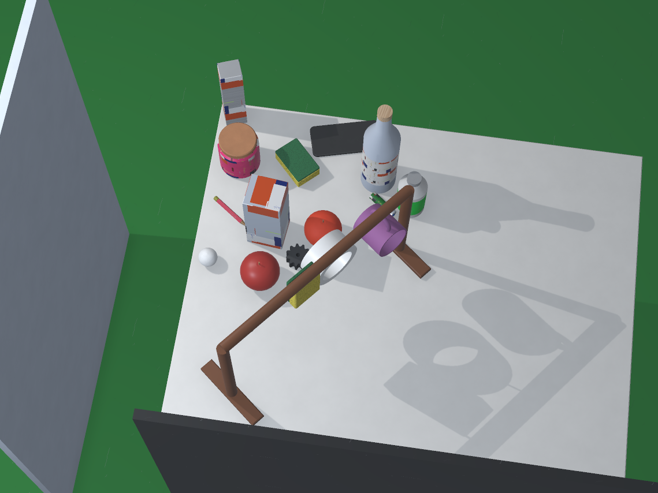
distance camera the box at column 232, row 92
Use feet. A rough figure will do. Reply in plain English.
Maybe 9 feet.
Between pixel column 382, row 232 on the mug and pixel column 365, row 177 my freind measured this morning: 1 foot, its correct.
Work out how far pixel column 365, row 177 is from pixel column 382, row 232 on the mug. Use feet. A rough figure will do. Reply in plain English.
1 foot
